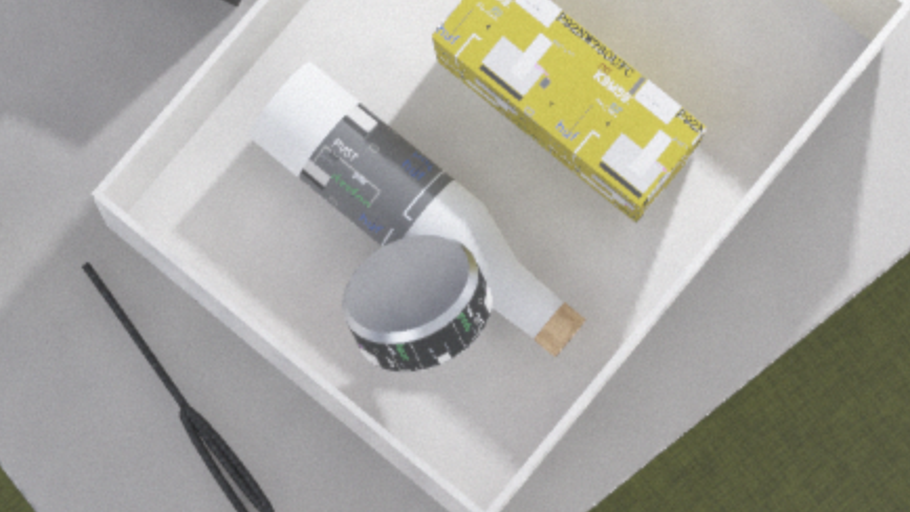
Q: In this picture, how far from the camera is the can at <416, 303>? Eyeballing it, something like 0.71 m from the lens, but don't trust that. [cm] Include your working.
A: Actual span ≈ 8.3 cm
Edges: (353, 335), (481, 271)
Span in the image = √((481 − 353)² + (335 − 271)²) = 143 px
Focal length ≈ 3330 px
Depth = focal length × actual span ÷ span in the image = 3330 × 8.3 ÷ 143 = 193.3 cm
